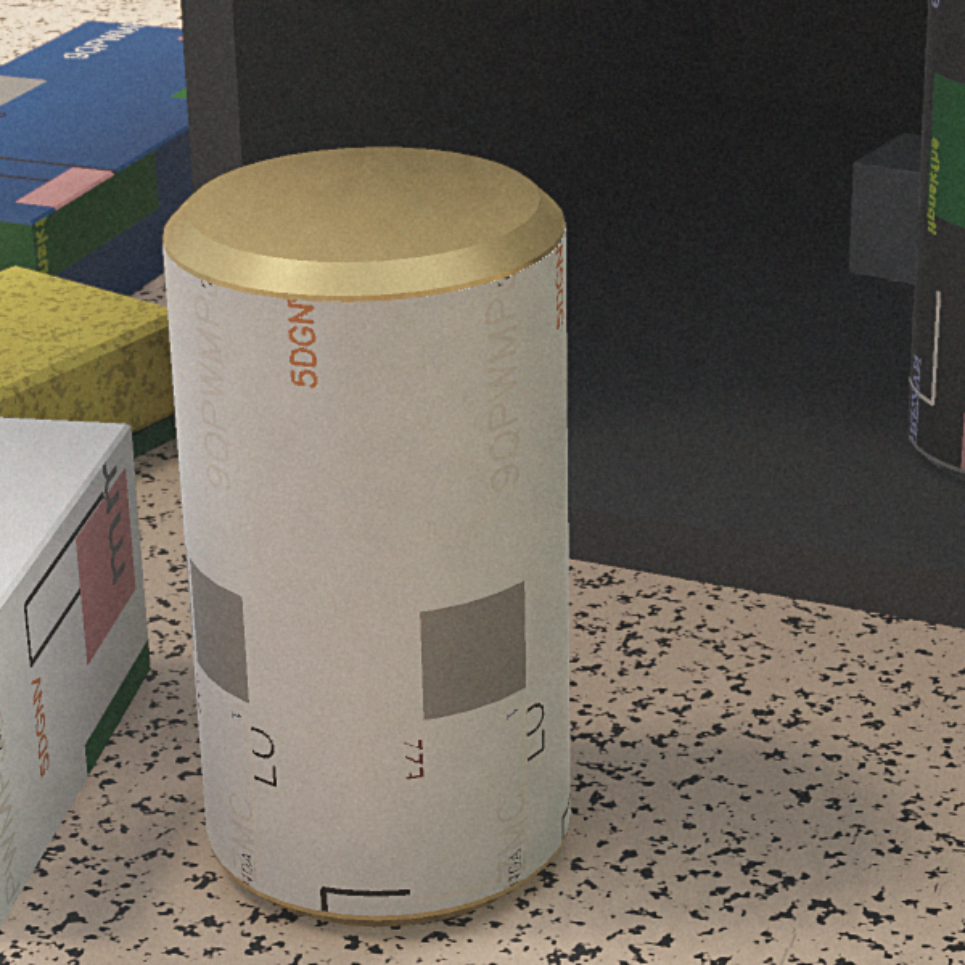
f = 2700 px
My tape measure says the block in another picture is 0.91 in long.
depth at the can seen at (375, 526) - 17 in
